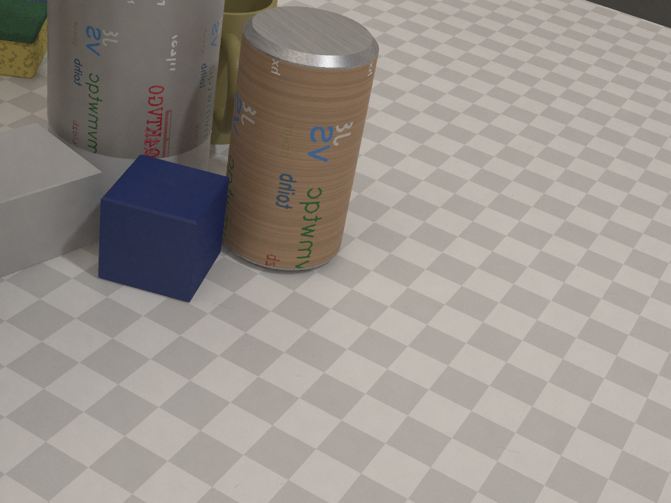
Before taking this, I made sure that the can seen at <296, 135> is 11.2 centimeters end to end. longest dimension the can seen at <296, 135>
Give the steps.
True span = 11.2 cm, as given
So the length is 11.2 cm.
